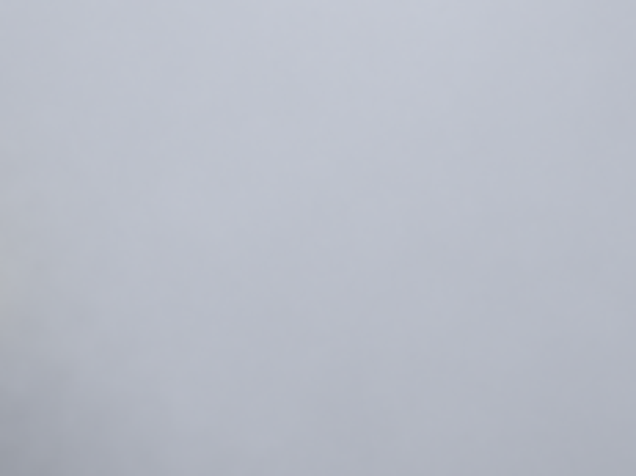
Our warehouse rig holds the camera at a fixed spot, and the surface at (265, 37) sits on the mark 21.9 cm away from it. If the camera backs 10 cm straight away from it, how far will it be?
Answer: That would be 31.9 cm.
